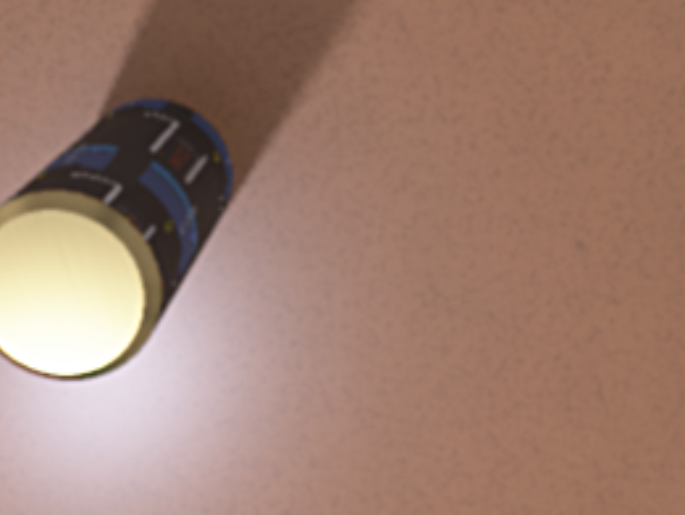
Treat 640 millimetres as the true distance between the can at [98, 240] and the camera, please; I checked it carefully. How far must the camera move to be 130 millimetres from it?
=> 510 millimetres.
